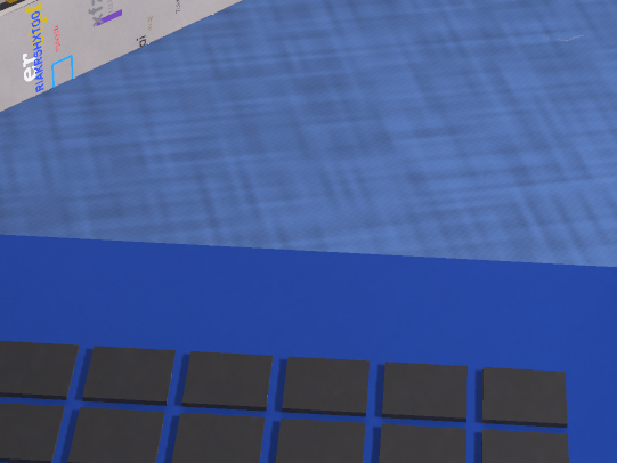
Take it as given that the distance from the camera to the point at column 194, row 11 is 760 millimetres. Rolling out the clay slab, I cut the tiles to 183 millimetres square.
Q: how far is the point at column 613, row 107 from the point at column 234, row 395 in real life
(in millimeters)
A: Roughly 204 mm.
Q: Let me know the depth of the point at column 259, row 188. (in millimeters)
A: Roughly 684 mm.
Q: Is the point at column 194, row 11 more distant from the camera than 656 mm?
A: Yes.
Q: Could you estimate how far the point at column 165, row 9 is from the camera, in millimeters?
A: Roughly 749 mm.
